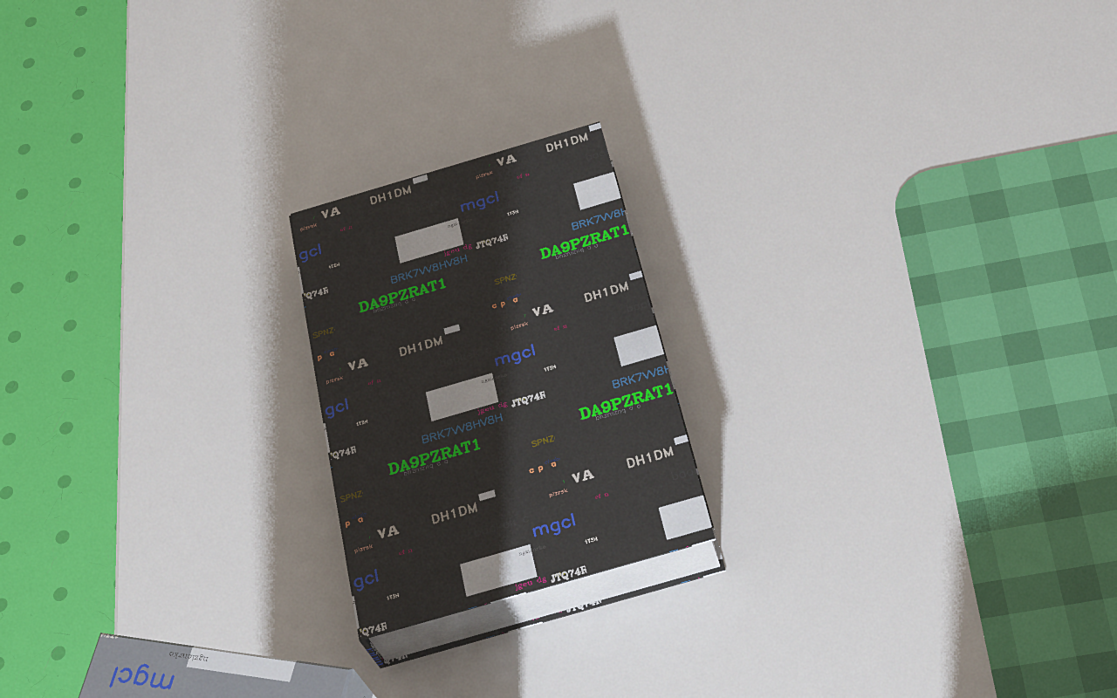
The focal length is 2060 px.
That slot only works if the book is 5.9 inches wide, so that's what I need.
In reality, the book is 5 inches wide.
